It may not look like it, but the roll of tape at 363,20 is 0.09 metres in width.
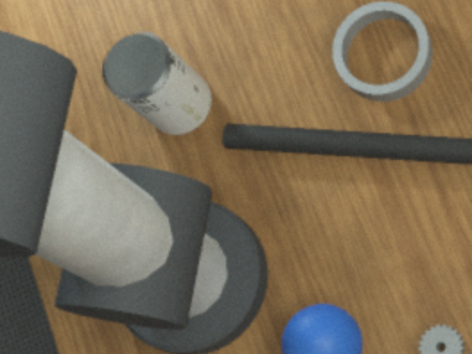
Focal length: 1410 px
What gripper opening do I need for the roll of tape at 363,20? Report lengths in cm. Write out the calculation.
Real span = 9.0 cm (your figure)
No estimate is needed, so the answer is 9.0 cm.
